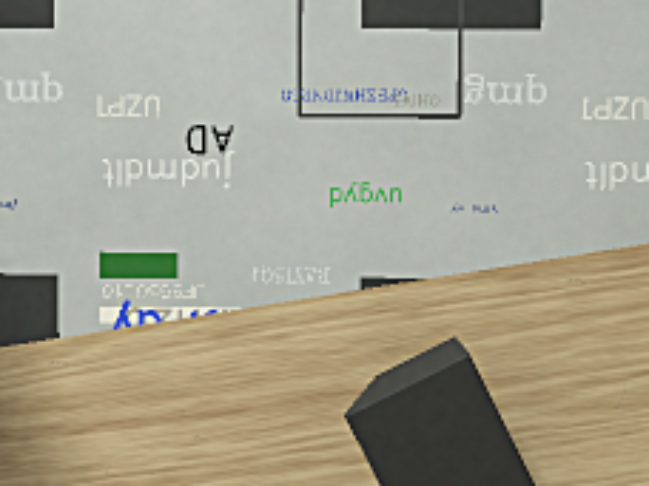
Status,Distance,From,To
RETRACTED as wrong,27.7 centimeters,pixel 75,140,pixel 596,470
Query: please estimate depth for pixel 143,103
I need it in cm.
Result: 25.1 centimeters
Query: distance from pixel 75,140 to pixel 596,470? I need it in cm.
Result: 23.7 centimeters
